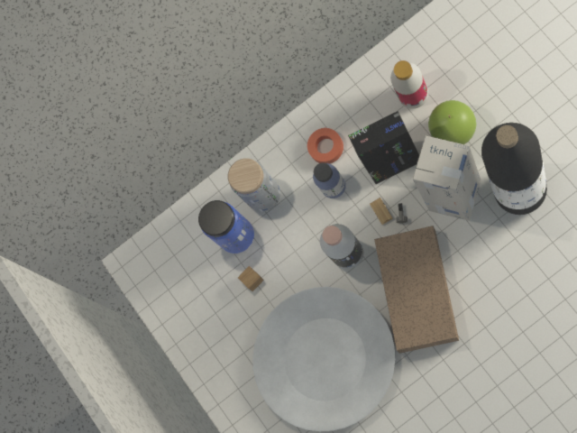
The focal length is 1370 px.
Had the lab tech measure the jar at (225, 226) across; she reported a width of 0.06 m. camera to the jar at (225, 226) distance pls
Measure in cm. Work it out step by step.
Physical span = 6.0 cm (from the question)
Edges: (213, 240), (238, 213)
Span in the image = sqrt((238 - 213)^2 + (240 - 213)^2) = 37 px
Depth = focal length * physical span / span in the image = 1370 * 6.0 / 37 = 222.2 cm
